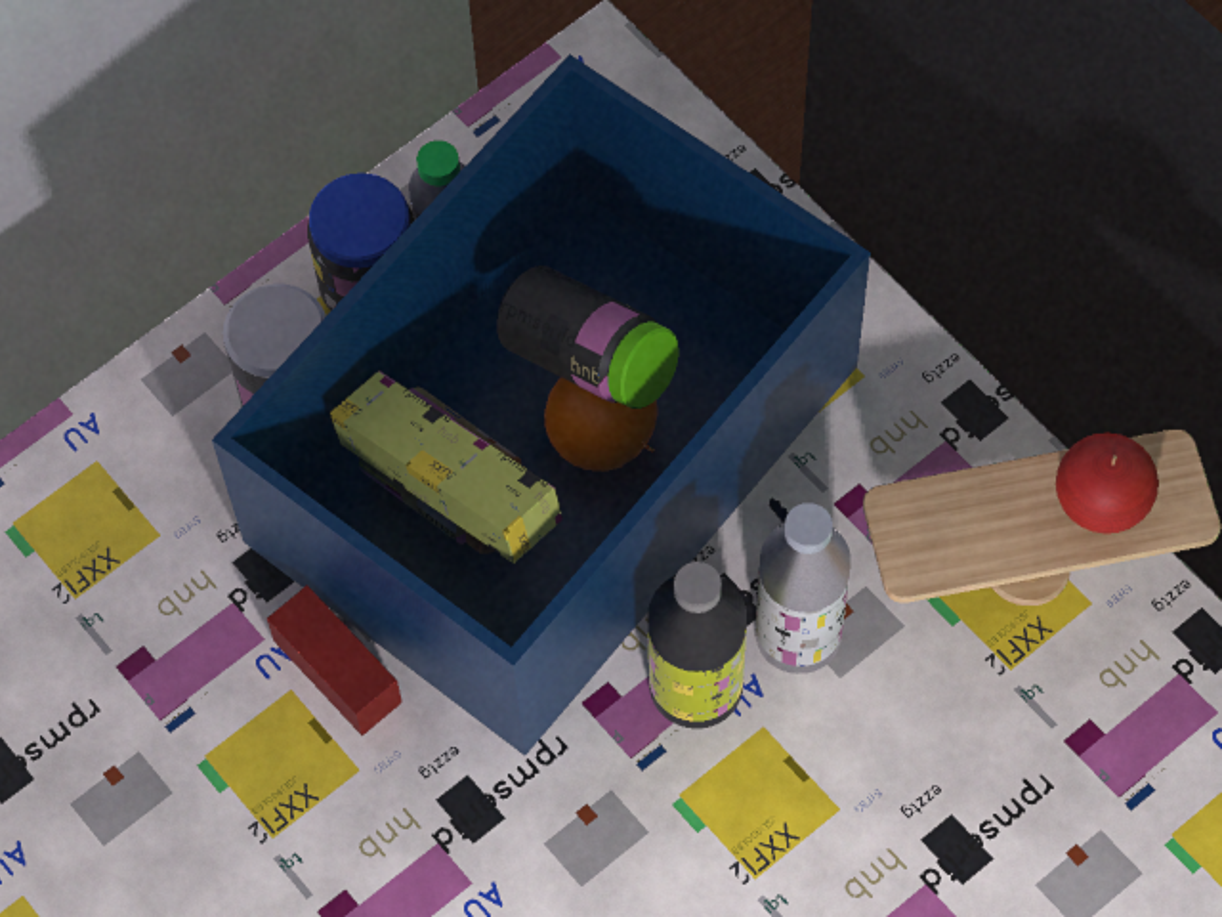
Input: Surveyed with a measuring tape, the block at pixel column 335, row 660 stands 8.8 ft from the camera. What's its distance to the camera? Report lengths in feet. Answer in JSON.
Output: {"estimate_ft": 8.8}
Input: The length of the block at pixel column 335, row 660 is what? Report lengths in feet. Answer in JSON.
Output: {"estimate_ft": 0.4}
